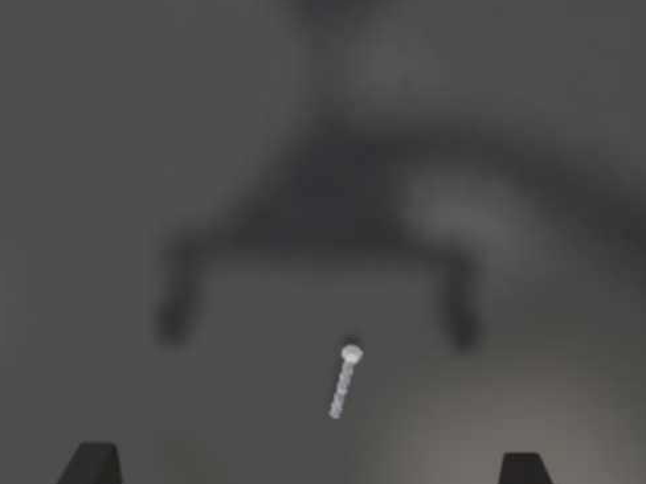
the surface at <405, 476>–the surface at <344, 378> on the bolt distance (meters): 0.046
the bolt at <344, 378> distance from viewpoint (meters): 0.149
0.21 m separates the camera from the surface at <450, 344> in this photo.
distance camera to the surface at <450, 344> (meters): 0.21
